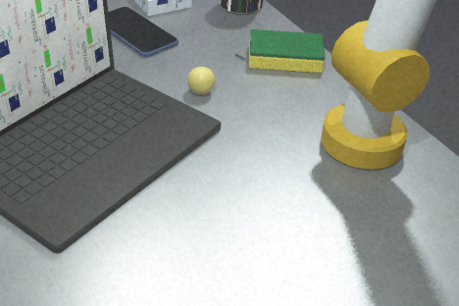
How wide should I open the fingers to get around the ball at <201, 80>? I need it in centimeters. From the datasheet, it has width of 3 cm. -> 3 cm
